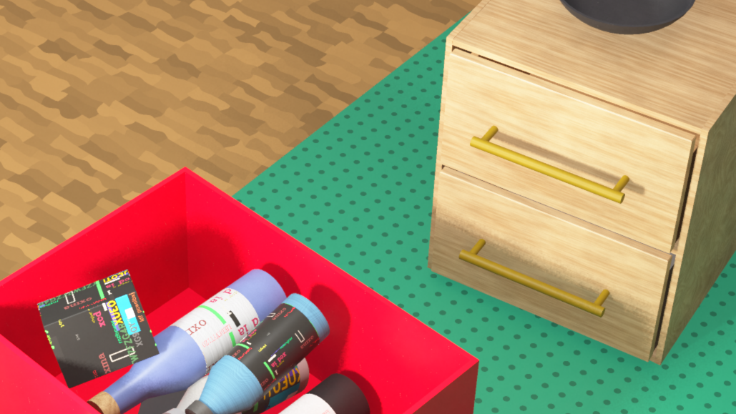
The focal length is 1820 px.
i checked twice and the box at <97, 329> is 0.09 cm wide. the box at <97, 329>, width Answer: It looks closer to 0.09 meters, so I'd double-check that 0.09 cm.
